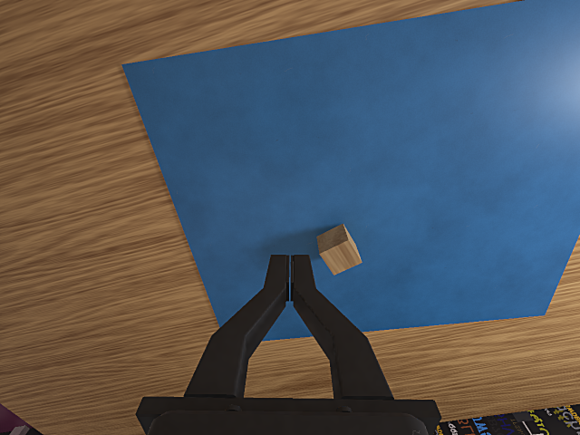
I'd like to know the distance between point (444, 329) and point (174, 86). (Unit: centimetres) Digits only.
46.1
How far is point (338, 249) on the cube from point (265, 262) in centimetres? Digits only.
9.8
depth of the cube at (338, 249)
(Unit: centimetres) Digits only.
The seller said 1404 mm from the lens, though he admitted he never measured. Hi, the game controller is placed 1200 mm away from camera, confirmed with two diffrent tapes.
29.6
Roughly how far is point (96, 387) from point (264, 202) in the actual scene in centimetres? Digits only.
46.3
